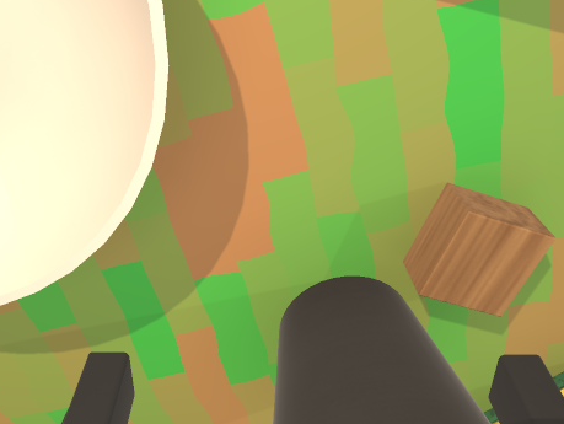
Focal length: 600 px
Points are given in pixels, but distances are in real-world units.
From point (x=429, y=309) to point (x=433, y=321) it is 0.007 m.
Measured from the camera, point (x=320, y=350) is 0.184 m away.
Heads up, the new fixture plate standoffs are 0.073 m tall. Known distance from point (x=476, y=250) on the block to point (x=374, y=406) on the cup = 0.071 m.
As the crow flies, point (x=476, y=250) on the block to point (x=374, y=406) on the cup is 0.071 m.
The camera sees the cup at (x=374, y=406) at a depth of 0.165 m.
